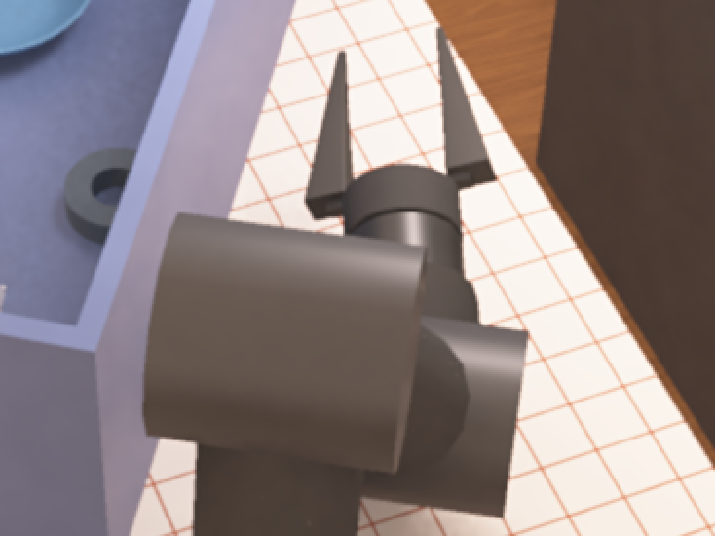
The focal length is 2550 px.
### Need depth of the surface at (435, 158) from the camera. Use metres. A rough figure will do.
1.63

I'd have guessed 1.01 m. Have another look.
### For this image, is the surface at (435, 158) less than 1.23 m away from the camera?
No

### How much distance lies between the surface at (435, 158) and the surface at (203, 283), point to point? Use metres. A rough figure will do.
0.56

